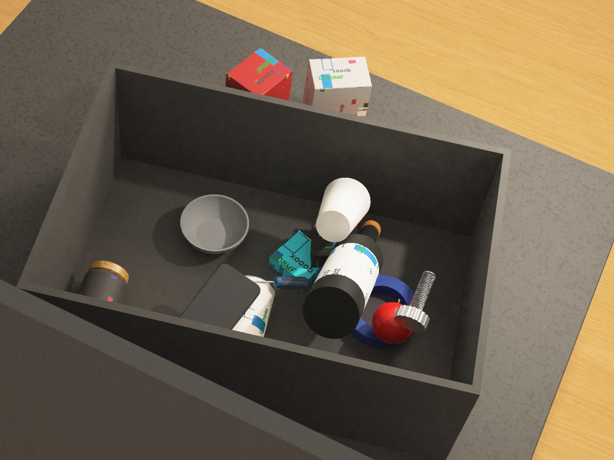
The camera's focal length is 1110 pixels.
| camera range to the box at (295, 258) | 5.6 ft |
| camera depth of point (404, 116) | 6.3 ft |
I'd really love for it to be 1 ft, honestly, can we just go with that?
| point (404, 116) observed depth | 6.3 ft |
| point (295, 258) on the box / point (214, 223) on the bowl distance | 0.5 ft |
